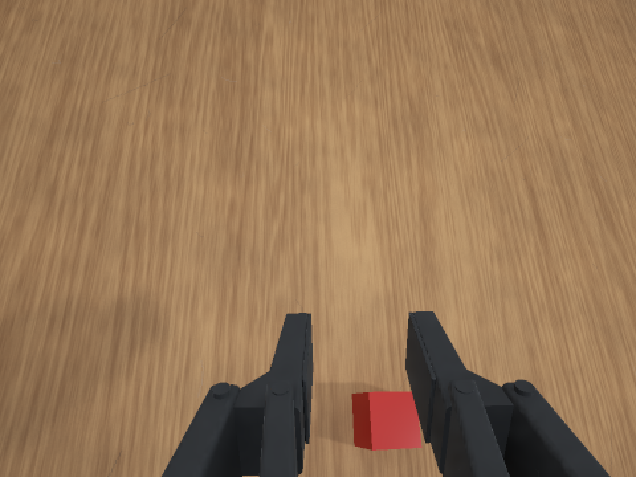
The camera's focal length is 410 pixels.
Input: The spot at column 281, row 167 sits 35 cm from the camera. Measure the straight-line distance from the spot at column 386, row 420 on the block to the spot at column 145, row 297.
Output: About 18.1 cm.
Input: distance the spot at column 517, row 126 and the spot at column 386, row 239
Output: About 22.5 cm.
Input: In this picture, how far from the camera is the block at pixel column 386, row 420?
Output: About 26 cm.
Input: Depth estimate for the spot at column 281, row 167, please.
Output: 35 cm.
